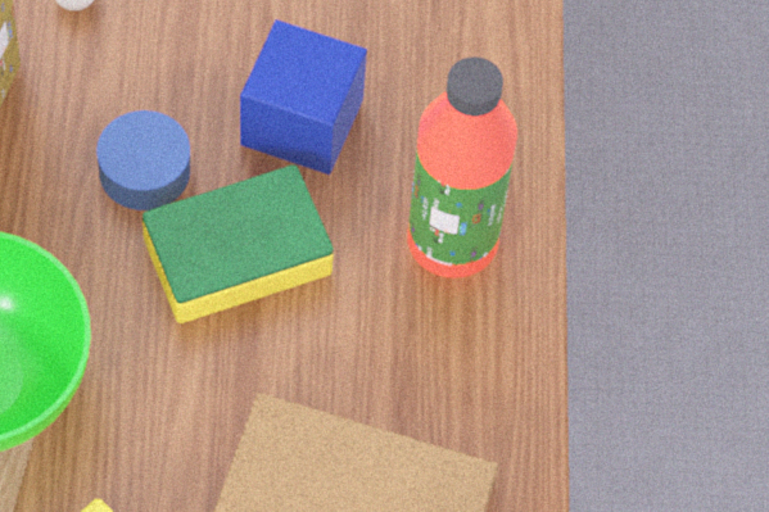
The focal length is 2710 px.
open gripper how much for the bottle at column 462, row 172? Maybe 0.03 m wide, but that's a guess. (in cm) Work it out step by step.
Distance from the camera ≈ 149.9 cm
Opposite edges: (416, 161), (510, 172)
Span in the image = √((510 − 416)² + (172 − 161)²) = 95 px
Physical span = distance from the camera × span in the image ÷ focal length = 149.9 × 95 ÷ 2710 = 5.3 cm
